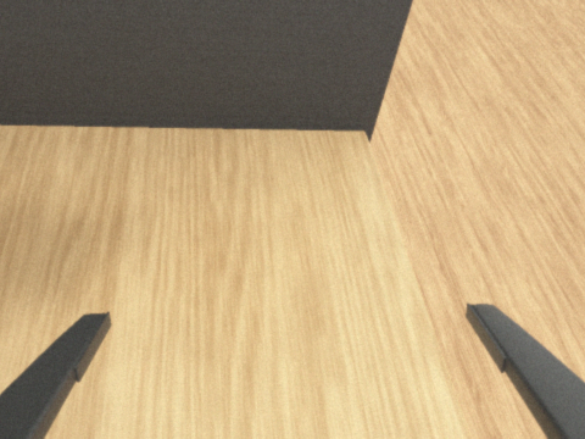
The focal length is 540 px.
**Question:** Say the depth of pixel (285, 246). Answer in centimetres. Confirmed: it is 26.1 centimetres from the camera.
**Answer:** 26.1

